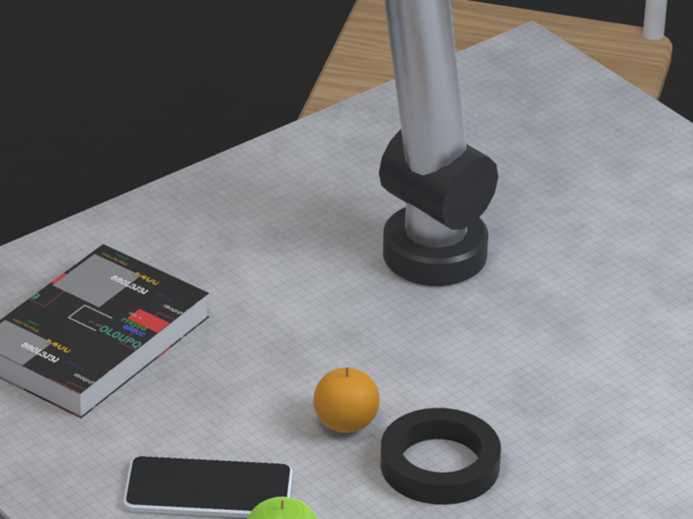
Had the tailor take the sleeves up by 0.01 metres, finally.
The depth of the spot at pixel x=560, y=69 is 3.4 metres.
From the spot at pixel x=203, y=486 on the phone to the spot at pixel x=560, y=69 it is 0.82 metres.
